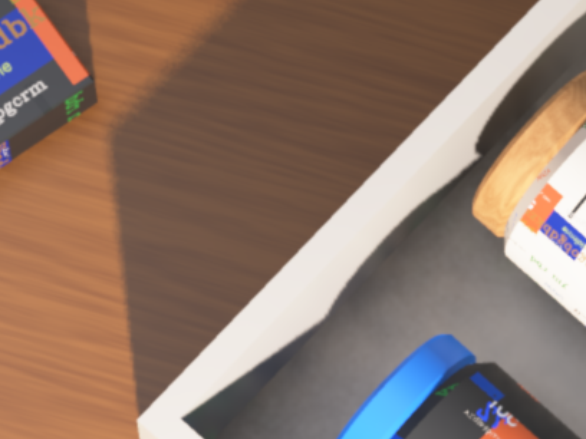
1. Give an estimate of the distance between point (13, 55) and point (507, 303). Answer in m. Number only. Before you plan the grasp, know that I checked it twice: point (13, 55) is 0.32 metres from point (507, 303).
0.32
